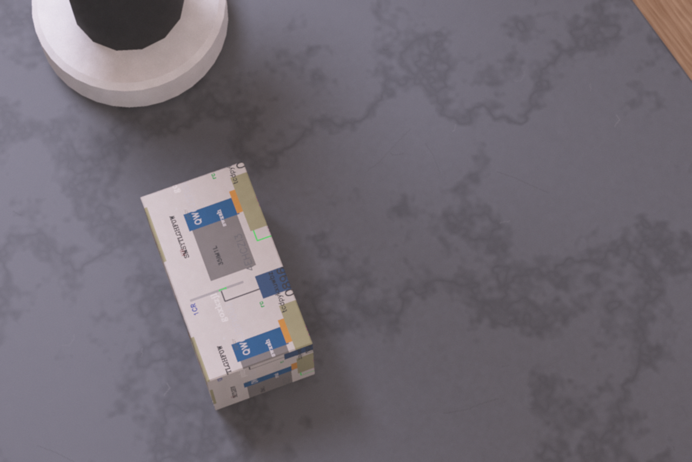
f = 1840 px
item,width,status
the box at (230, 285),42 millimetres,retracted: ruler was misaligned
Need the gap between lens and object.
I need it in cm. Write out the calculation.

Physical size ≈ 6.6 cm
Endpoints: (177, 303), (282, 266)
Size in the image = √((282 − 177)² + (303 − 266)²) = 111 px
Distance from the camera = focal length × physical size / size in the image = 1840 × 6.6 / 111 = 109.4 cm
